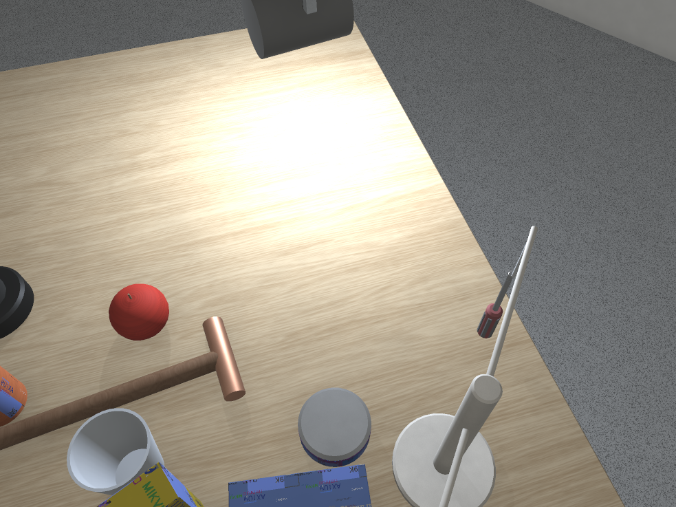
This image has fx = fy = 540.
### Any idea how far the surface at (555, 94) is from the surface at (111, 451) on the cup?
~241.7 cm

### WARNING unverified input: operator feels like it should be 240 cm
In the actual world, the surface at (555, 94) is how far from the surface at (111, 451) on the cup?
~241.7 cm

